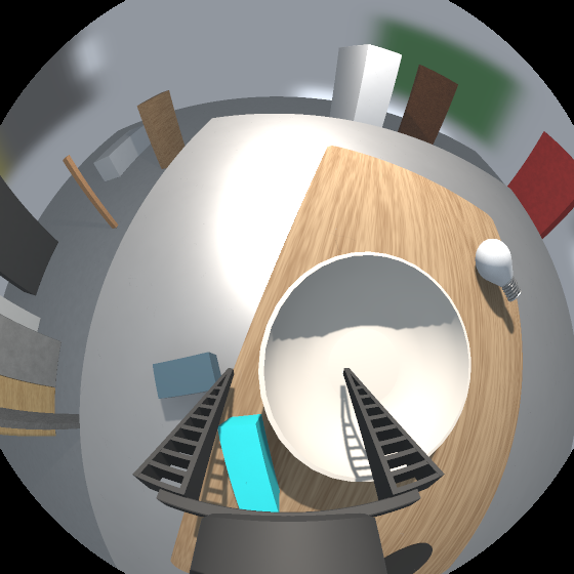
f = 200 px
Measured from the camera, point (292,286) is 5 inches away.
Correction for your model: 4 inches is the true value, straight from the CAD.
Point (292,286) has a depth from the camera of 4 inches.
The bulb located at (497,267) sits 5 inches from the camera.
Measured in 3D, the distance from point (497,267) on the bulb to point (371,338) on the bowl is 6 inches.
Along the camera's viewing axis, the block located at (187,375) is 4 inches out.
